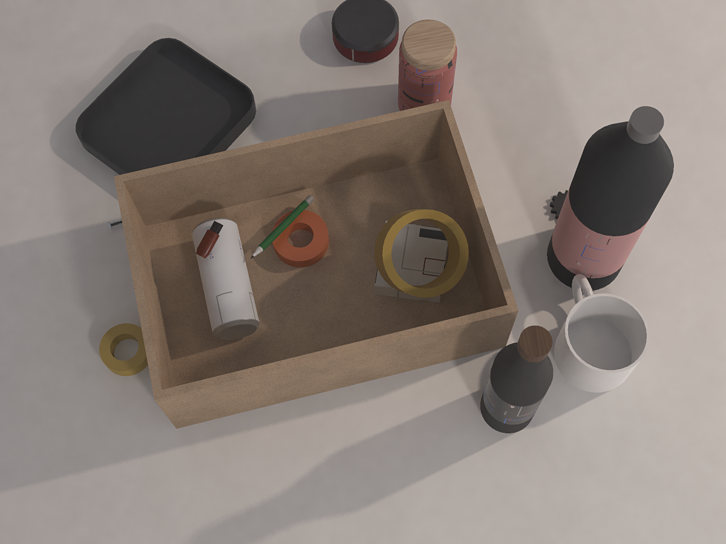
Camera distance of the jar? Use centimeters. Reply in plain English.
116.8 cm, roughly.
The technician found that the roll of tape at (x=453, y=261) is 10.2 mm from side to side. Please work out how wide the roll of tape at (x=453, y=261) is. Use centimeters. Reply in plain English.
10.2 mm can't be right. It looks like about 10.2 cm.
